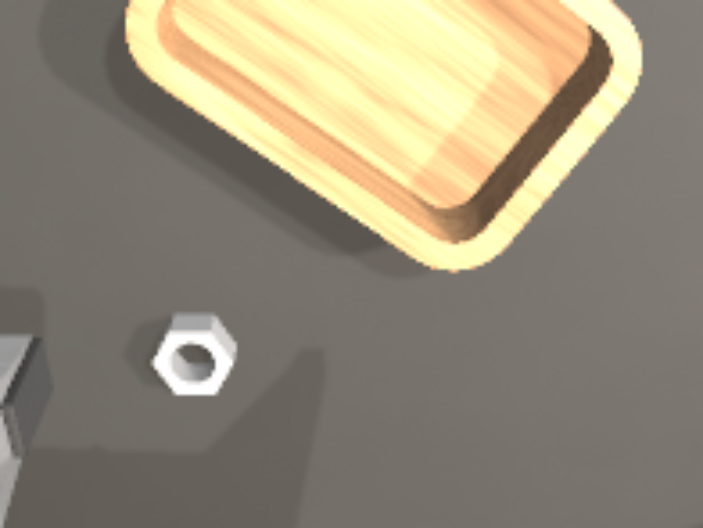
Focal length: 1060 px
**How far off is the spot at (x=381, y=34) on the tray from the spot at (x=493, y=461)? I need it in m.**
0.13 m

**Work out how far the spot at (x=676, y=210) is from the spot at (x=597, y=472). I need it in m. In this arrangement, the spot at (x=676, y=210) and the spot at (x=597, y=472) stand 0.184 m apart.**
0.184 m

